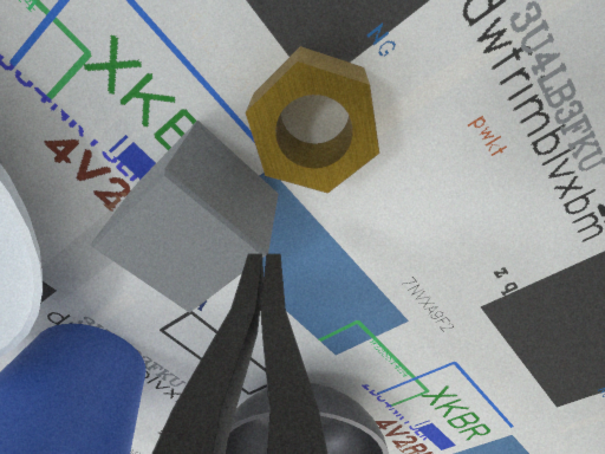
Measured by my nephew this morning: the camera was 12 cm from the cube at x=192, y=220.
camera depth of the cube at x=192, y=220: 12 cm
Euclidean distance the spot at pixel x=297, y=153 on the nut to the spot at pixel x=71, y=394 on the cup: 13.5 cm
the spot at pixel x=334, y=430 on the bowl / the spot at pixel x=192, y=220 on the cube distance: 17.7 cm
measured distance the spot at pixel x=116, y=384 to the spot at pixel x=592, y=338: 22.1 cm
